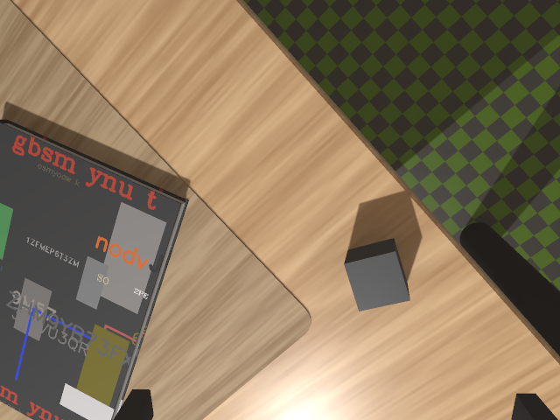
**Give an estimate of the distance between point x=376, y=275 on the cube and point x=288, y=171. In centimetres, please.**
8.3 cm

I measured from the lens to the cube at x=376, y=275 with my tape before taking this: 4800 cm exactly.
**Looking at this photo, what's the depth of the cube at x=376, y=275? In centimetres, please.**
About 23.9 cm, going by the photo. Is 4800 cm a typo?

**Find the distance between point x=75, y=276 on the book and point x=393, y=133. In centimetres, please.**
99.3 cm

